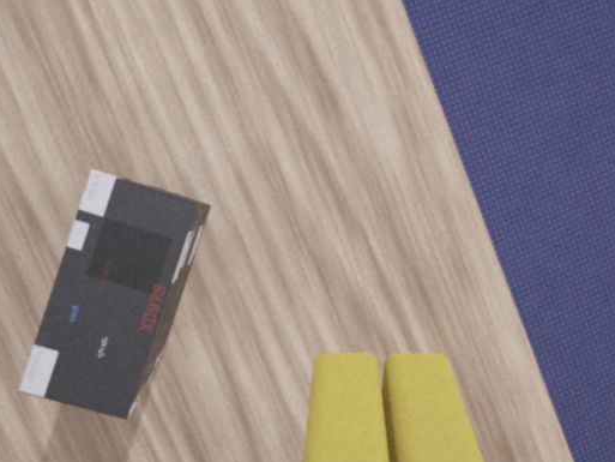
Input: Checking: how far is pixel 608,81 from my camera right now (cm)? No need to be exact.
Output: The camera is separated from pixel 608,81 by 119 cm.
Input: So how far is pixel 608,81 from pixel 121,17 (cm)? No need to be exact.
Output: The vector from pixel 608,81 to pixel 121,17 has a length of 121 cm.
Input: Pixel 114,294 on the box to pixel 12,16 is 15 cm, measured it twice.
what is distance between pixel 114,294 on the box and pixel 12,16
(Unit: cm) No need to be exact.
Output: Measured point to point, pixel 114,294 on the box and pixel 12,16 are 15 cm apart.
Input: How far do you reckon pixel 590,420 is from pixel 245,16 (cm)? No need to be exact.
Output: Measured in 3D, the distance from pixel 590,420 to pixel 245,16 is 124 cm.
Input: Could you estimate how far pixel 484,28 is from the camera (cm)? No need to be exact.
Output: The depth of pixel 484,28 is 113 cm.
